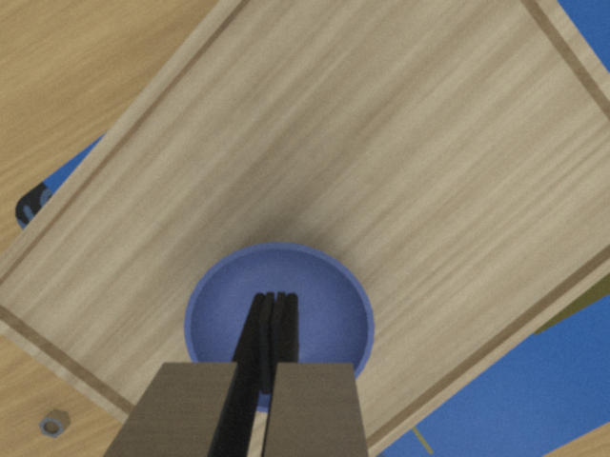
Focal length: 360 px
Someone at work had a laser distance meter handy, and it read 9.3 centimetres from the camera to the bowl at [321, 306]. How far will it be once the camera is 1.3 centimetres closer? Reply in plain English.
That would be 8 centimetres.
